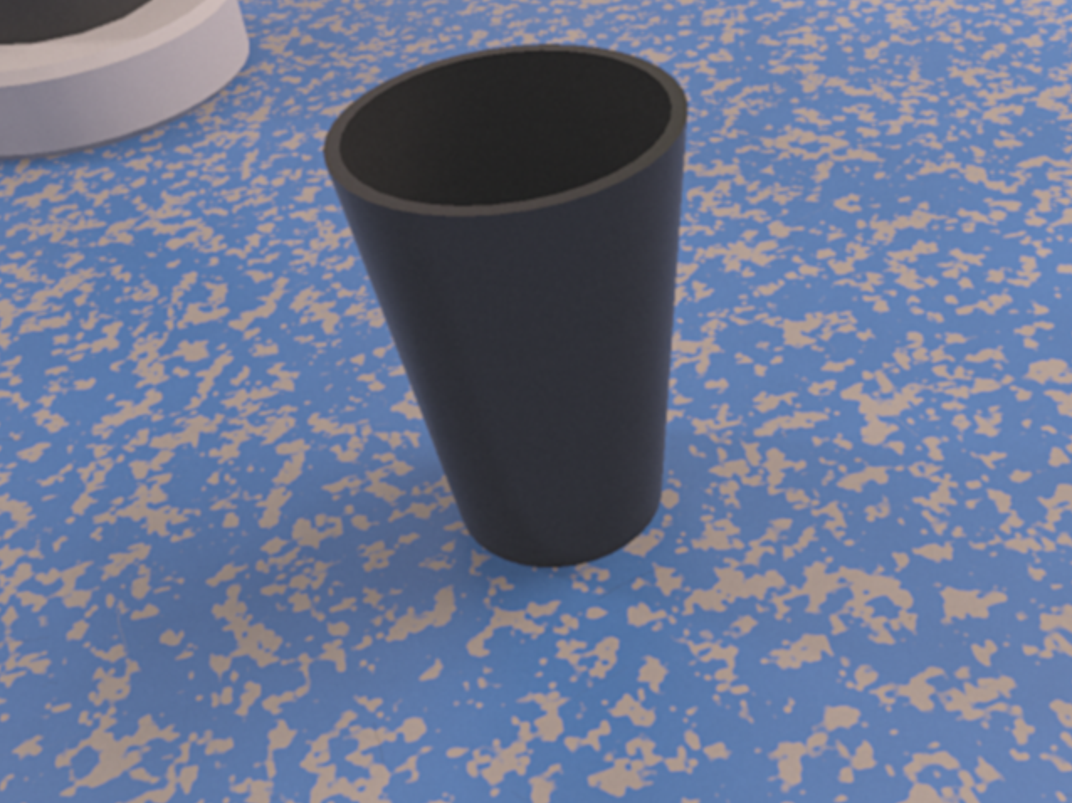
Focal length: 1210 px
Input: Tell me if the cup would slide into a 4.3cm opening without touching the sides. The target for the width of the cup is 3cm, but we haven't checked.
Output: no
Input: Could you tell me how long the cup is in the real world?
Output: 10.7cm
